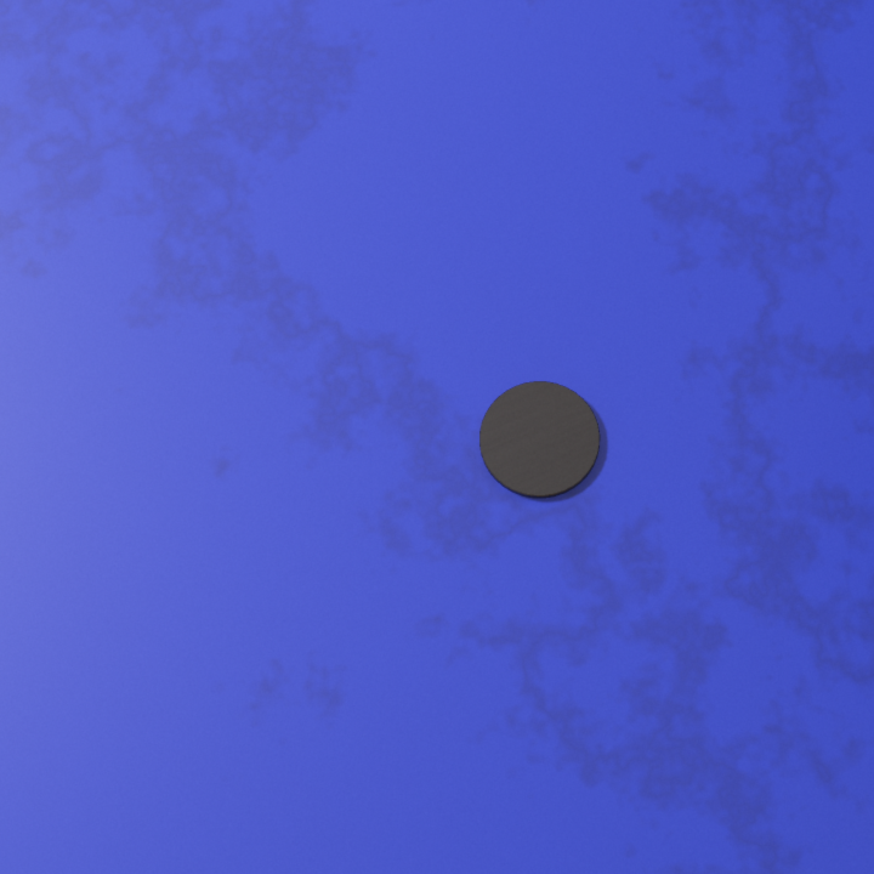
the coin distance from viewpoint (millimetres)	428
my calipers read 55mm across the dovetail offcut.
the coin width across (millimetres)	25
